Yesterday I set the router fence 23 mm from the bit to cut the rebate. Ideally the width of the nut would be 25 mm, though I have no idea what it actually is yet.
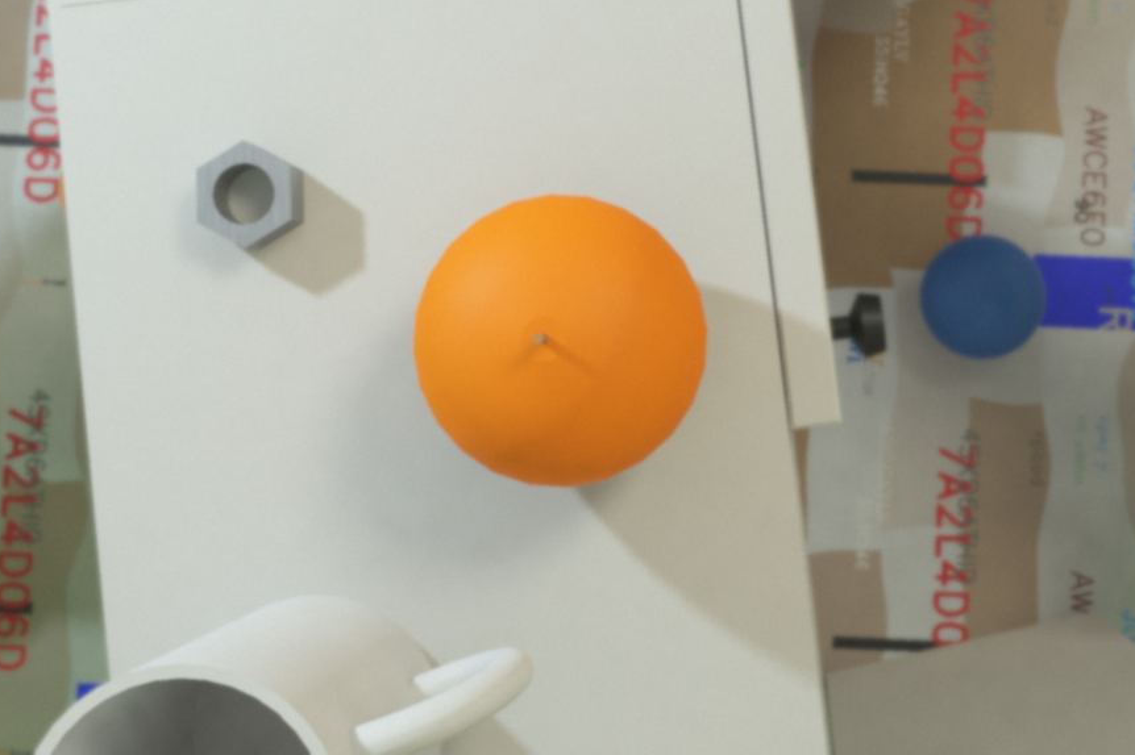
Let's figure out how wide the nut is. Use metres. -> Around 0.032m, I'd say.
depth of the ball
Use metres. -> It's about 0.929m away.
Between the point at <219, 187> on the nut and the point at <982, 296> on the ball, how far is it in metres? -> Roughly 0.503m in a straight line.
